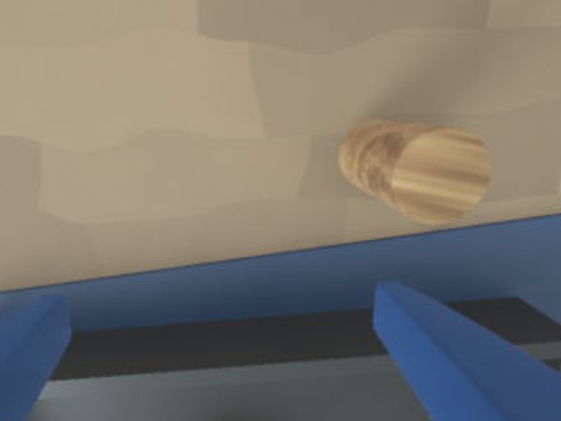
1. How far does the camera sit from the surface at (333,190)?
18.1 cm
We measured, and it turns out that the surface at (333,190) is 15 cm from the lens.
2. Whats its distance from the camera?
15 cm
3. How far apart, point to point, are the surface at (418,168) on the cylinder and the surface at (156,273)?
10 cm
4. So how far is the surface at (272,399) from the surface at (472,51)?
15.5 cm
